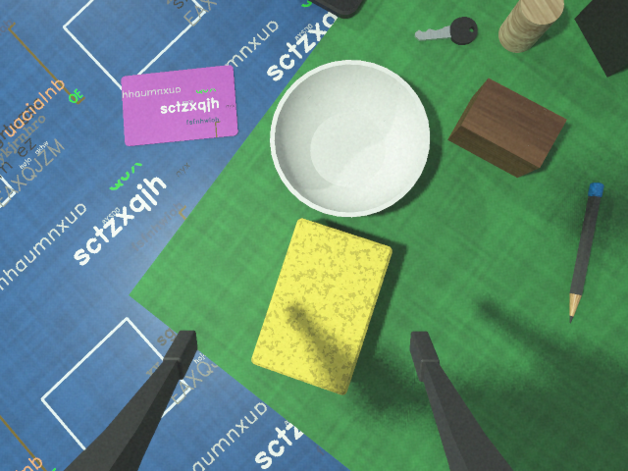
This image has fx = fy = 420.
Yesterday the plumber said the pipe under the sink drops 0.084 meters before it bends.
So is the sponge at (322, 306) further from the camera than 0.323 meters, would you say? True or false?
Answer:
false
